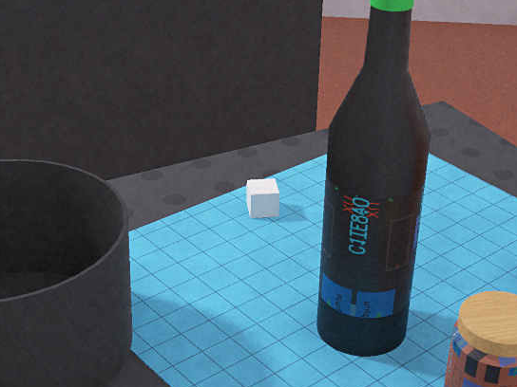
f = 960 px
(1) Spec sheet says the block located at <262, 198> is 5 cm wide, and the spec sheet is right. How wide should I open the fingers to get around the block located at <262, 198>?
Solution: 5 cm
